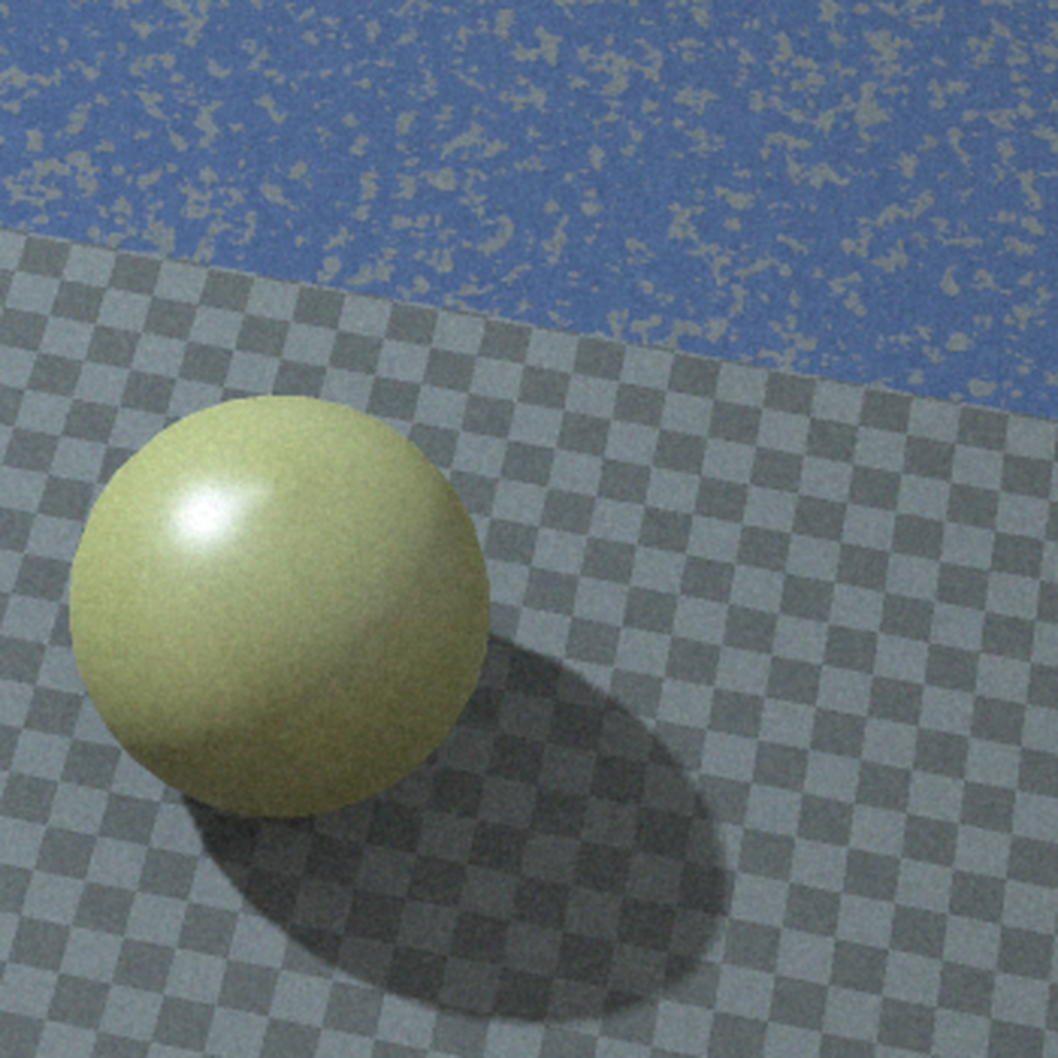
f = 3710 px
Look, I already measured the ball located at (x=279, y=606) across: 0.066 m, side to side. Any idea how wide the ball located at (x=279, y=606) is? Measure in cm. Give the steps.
Physical size ≈ 6.6 cm, as given
There's nothing to calculate: the width is 6.6 cm.
